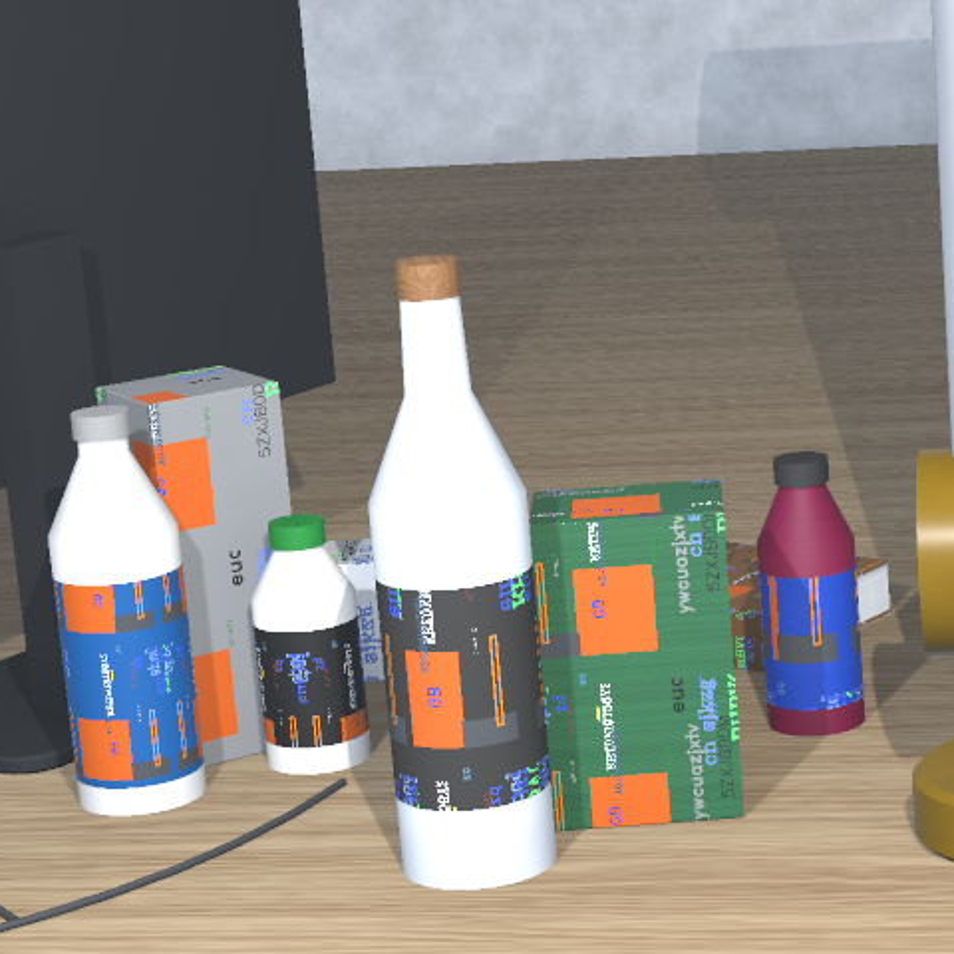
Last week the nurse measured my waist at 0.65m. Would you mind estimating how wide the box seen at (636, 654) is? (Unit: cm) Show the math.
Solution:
Distance from the camera ≈ 156.9 cm
Opposite edges: (541, 662), (731, 648)
Span in the image = √((731 - 541)² + (662 - 648)²) = 191 px
Focal length ≈ 3140 px
True span = distance from the camera · span in the image / focal length = 156.9 · 191 / 3140 = 9.5 cm
